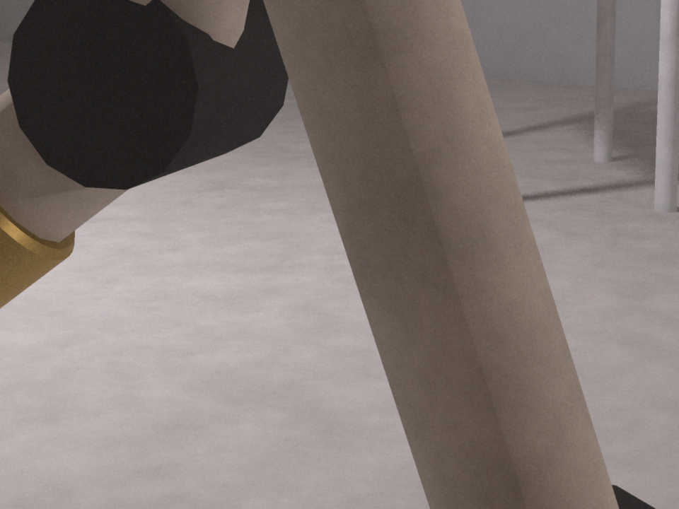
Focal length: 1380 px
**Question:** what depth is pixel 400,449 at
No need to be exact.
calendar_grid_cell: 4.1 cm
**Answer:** 97 cm.

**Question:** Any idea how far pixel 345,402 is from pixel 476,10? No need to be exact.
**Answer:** roughly 233 cm

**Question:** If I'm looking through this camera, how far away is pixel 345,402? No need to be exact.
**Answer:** About 107 cm from the camera.

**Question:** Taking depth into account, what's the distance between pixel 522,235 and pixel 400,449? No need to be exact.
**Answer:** Straight line: 57 cm.

